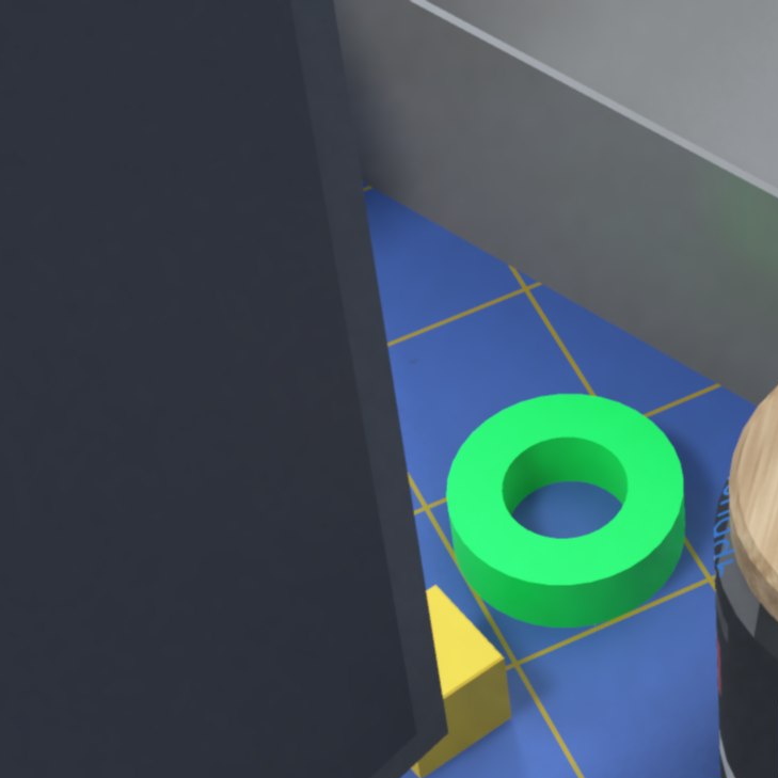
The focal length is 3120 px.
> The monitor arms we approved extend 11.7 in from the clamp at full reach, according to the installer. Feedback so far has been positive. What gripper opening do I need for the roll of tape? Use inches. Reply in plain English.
Measured across, the roll of tape comes to 2.3 in.
